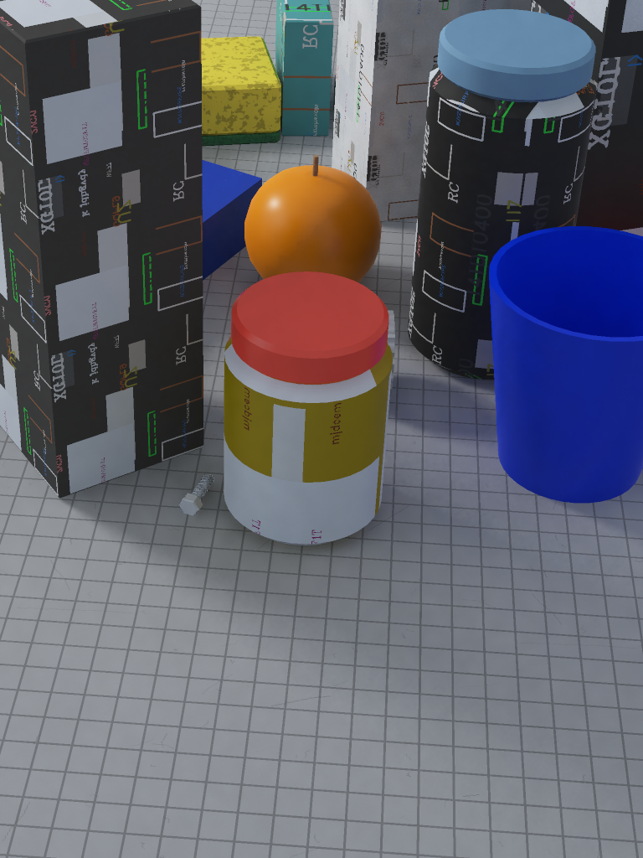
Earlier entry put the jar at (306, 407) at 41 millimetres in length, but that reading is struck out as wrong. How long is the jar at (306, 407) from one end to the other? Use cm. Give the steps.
Depth ≈ 61.9 cm
Opposite edges: (306, 545), (309, 272)
Size in the image = sqrt((309 - 306)^2 + (545 - 272)^2) = 273 px
Focal length ≈ 1580 px
Physical size = depth * size in the image / focal length = 61.9 * 273 / 1580 = 10.7 cm
